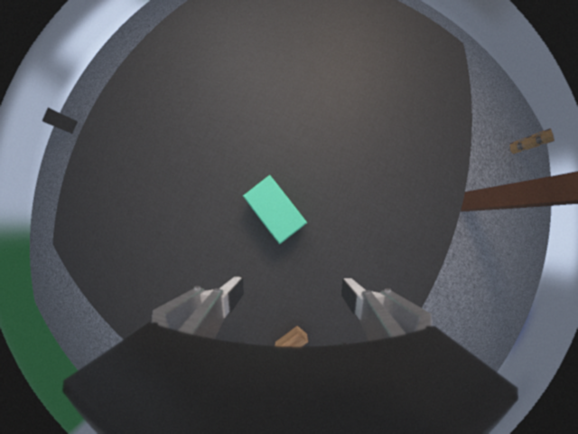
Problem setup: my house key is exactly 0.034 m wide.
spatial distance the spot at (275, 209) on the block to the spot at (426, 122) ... 0.29 m
